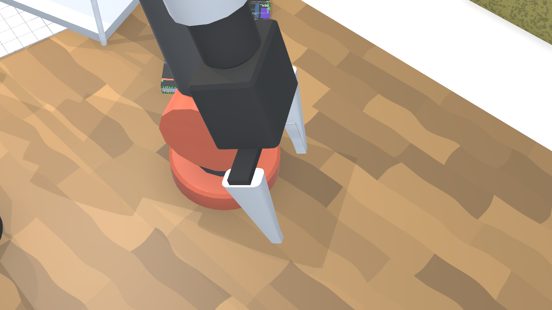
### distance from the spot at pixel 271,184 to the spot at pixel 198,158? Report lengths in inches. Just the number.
4.5

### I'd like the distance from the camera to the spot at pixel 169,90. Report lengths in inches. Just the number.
36.7

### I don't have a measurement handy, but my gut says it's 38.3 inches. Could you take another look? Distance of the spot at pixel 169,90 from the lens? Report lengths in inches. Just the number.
36.7

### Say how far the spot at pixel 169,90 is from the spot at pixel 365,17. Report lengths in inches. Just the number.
43.7

